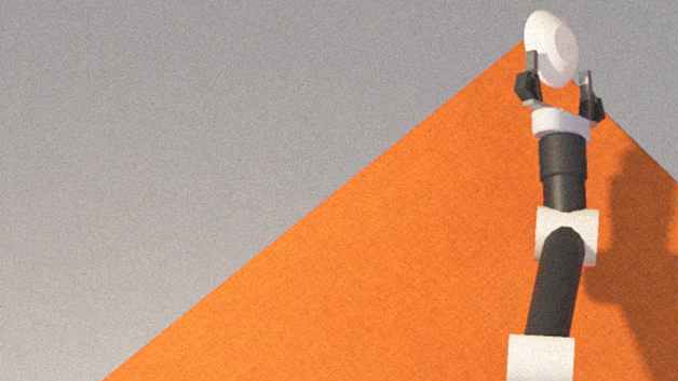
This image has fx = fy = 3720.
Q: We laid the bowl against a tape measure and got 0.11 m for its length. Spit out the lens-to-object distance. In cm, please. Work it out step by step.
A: Actual span ≈ 11.0 cm, as given
Opposite edges: (535, 12), (569, 80)
Span in pixels = √((569 − 535)² + (80 − 12)²) = 76 px
Depth = focal length × actual span ÷ span in pixels = 3720 × 11.0 ÷ 76 = 538.4 cm
